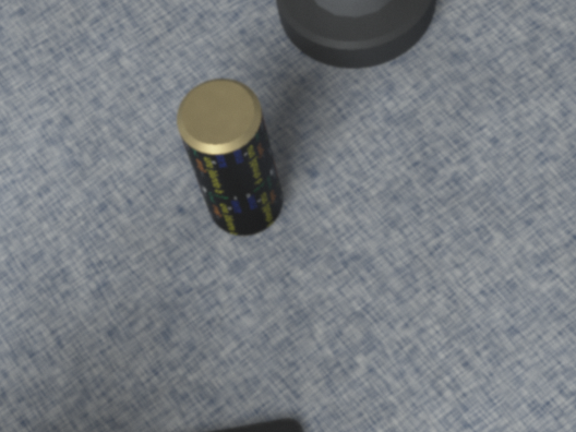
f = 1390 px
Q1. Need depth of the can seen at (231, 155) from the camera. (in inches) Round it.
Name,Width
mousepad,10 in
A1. 33

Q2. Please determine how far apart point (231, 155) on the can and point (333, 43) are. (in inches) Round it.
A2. 7

